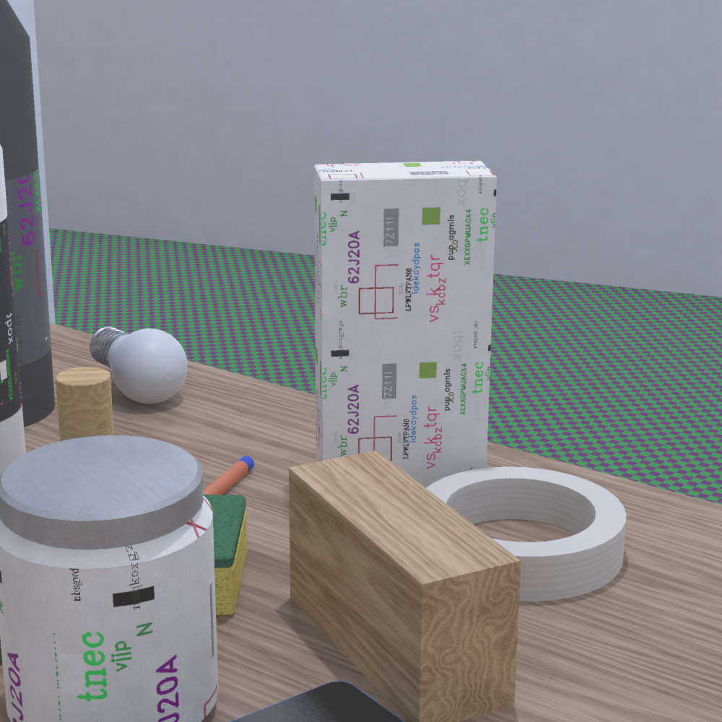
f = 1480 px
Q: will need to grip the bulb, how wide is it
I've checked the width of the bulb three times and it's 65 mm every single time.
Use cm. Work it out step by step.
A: Actual span = 6.5 cm (as stated)
Answer: 6.5 cm
